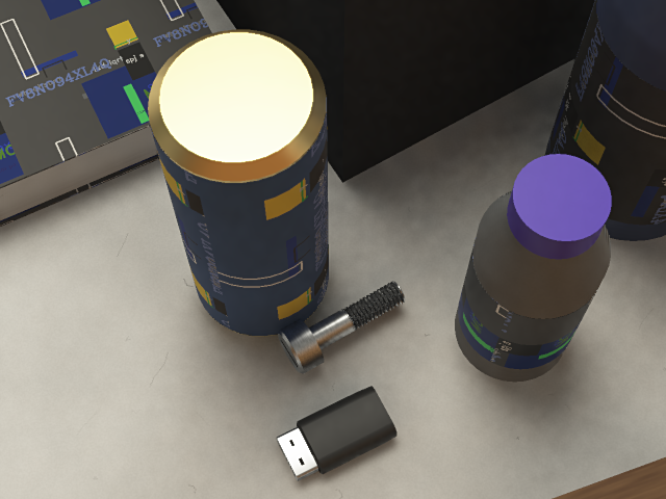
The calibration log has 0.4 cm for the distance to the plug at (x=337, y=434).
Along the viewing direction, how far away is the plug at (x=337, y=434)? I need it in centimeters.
Roughly 41.8 cm. The 0.4 cm figure must have the wrong number or unit.

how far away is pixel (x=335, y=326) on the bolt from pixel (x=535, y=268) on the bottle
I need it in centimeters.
9.9 cm.

